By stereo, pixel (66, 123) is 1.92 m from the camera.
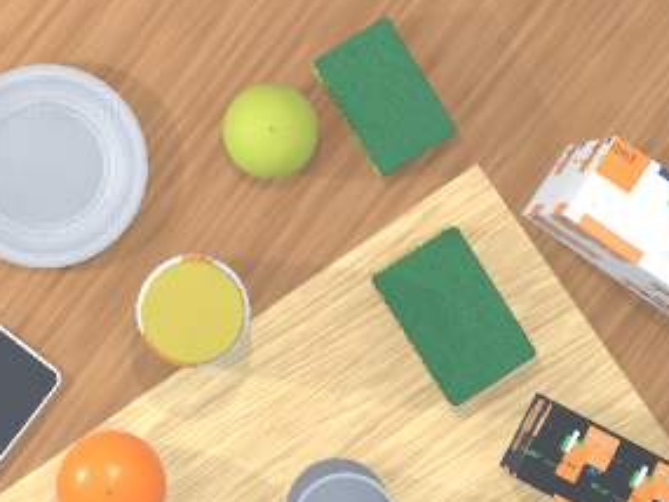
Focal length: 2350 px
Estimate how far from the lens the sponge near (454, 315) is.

1.91 m

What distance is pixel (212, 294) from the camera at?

1.82 m

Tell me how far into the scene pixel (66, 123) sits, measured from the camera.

1.92 m

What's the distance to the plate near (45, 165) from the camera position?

1.92 m

